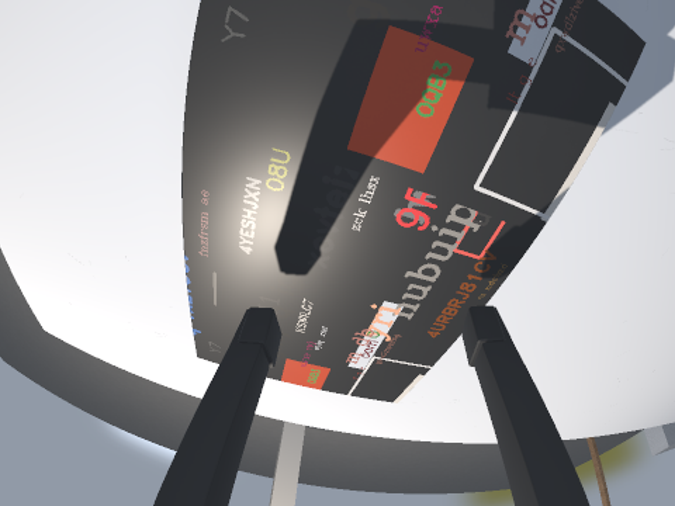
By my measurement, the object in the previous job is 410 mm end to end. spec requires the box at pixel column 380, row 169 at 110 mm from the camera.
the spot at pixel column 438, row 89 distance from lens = 83 mm.
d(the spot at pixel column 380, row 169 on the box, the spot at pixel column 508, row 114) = 44 mm.
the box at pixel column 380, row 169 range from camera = 101 mm.
